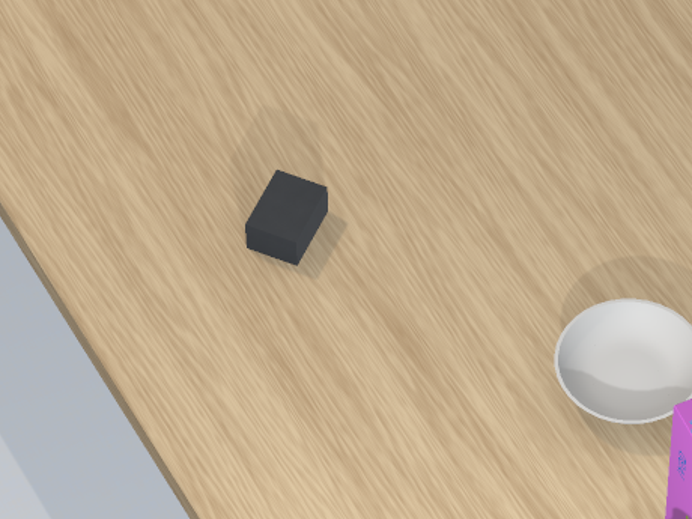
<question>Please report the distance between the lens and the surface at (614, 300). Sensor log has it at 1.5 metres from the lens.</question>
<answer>1.5 metres</answer>
